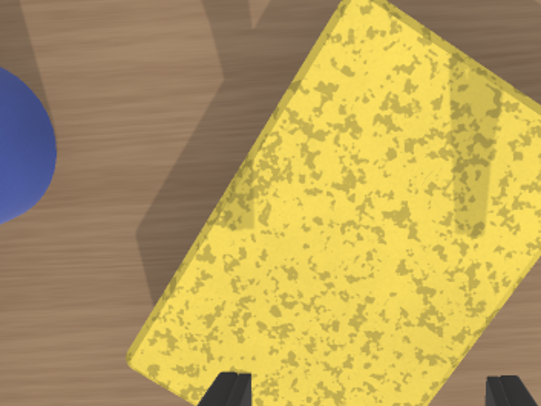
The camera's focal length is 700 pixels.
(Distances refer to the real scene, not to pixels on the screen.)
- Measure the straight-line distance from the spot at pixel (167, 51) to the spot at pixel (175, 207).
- 4.2 centimeters.
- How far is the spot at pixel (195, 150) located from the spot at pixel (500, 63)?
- 8.4 centimeters.
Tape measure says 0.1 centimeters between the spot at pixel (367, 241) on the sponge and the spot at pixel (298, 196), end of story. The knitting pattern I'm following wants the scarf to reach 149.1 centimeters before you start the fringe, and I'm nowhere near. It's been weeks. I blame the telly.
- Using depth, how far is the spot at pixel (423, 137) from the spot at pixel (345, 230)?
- 2.9 centimeters.
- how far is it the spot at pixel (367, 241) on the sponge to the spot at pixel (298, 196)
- I think there's been a mix-up: it looks like 1.9 centimeters, not 0.1 centimeters.
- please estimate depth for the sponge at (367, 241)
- 16.4 centimeters.
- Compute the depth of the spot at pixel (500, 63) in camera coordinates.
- 17.6 centimeters.
